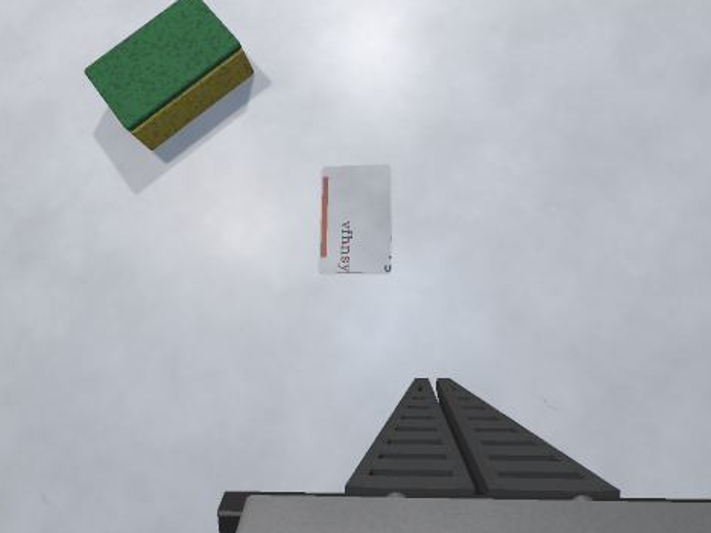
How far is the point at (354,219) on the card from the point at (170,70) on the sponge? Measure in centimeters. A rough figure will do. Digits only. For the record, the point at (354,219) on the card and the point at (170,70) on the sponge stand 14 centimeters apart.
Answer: 14
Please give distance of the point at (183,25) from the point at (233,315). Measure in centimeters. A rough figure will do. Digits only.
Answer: 18
